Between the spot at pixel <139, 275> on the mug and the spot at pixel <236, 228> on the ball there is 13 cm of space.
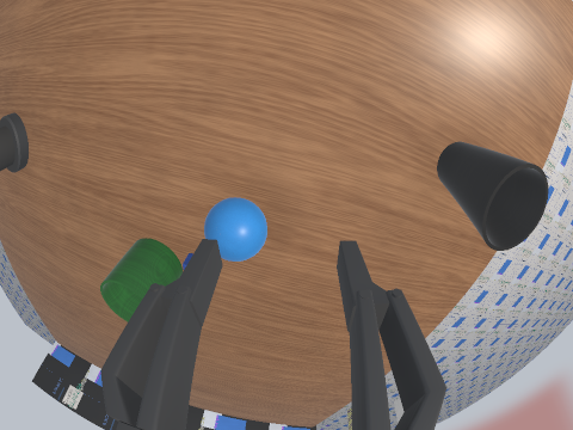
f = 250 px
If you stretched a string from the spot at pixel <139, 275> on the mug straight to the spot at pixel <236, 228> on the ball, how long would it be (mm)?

130mm

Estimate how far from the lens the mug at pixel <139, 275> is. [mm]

229mm

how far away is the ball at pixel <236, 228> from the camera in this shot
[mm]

199mm

